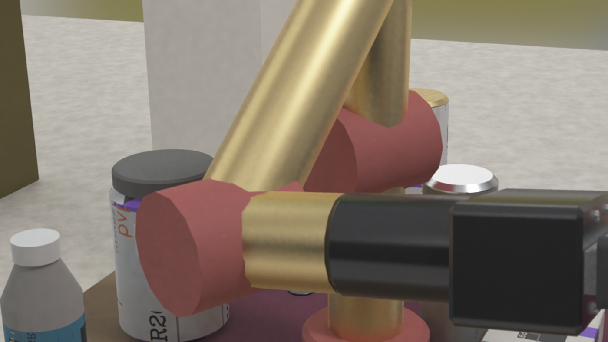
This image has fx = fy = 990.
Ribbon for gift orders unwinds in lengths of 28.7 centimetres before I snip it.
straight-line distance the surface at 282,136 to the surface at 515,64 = 440 centimetres
